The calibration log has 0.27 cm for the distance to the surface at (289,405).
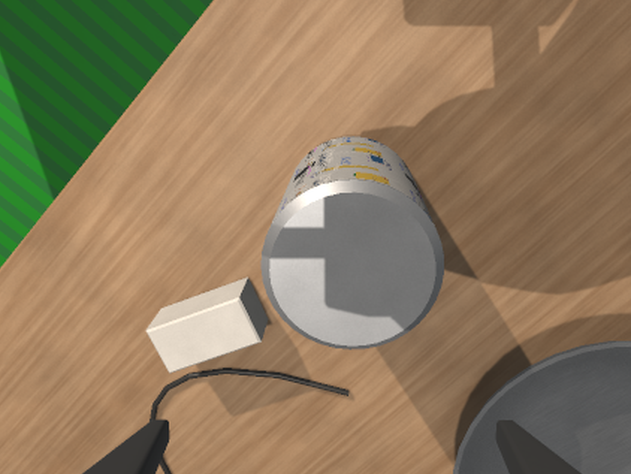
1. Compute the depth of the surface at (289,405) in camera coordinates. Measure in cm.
It looks closer to 37.6 cm, so I'd double-check that 0.27 cm.
